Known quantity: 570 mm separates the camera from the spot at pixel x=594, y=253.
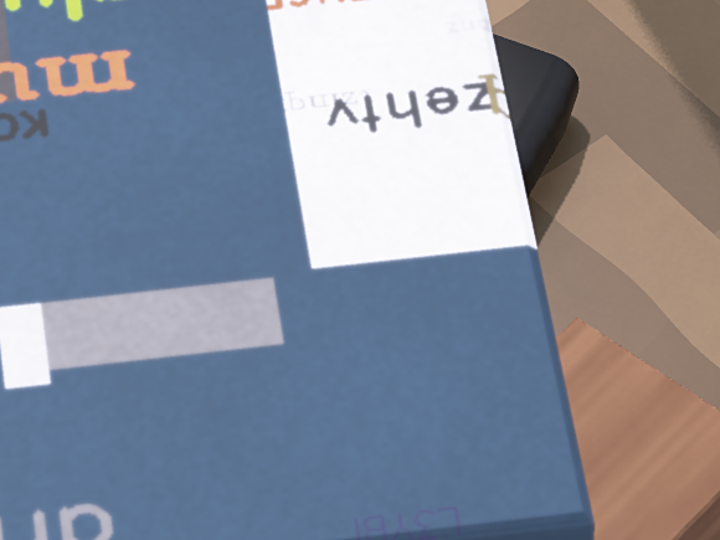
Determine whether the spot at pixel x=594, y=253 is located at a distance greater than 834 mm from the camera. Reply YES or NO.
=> NO
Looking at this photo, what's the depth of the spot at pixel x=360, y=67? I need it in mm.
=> 384
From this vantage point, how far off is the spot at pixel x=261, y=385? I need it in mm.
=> 363
